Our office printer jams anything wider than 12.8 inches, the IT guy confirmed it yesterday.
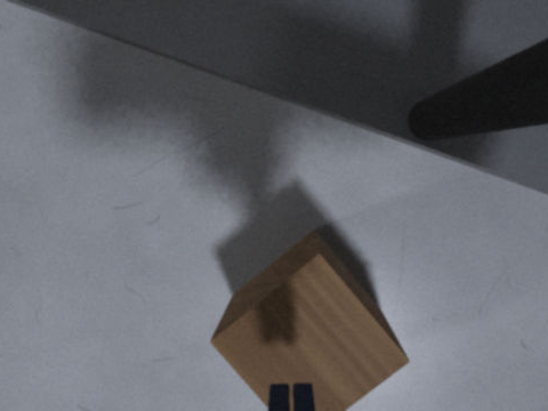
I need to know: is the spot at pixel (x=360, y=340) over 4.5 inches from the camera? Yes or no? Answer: yes
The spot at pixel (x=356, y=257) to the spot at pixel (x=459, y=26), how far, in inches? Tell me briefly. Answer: Straight line: 33.1 inches.
